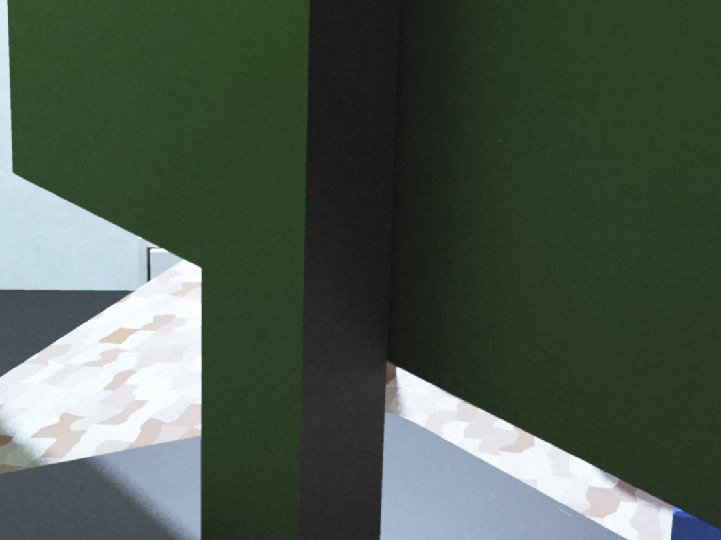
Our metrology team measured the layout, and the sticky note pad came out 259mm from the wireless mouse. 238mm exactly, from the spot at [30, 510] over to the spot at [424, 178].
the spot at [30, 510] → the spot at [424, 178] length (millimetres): 238
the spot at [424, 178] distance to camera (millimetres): 479
